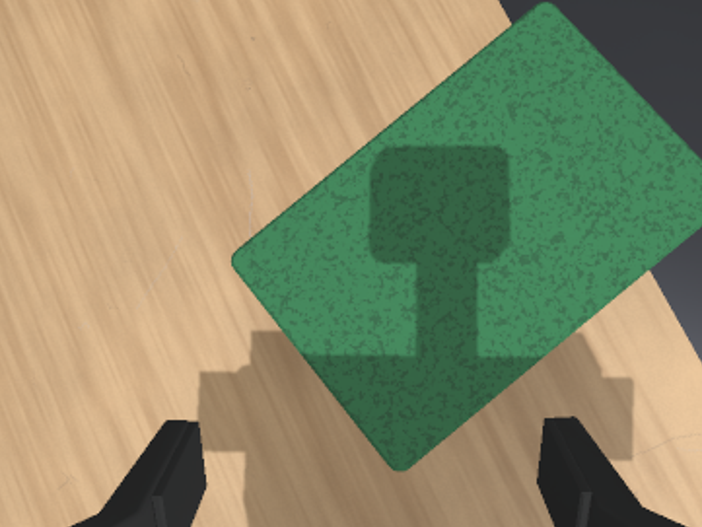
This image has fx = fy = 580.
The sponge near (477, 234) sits 0.146 meters from the camera.
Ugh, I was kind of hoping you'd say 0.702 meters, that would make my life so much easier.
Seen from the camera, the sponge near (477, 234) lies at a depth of 0.146 meters.
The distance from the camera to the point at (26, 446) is 0.186 meters.
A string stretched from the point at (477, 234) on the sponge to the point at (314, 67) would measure 0.085 meters.
